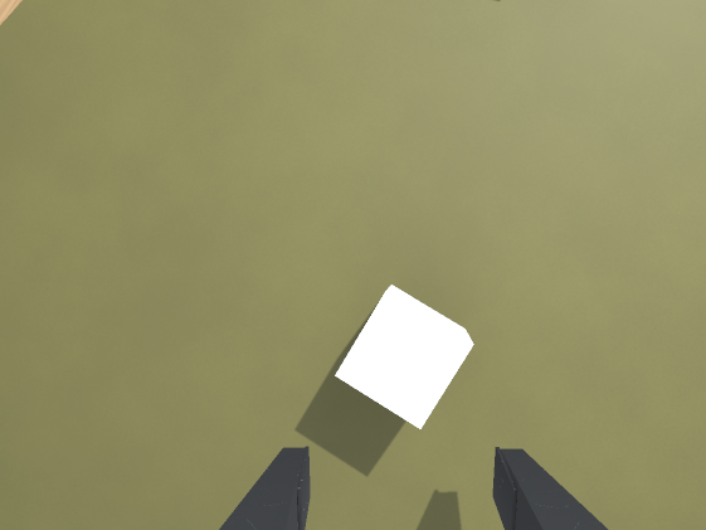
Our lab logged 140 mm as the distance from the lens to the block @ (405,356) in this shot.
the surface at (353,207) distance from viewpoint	168 mm
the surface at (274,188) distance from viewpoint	171 mm
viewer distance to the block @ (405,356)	140 mm
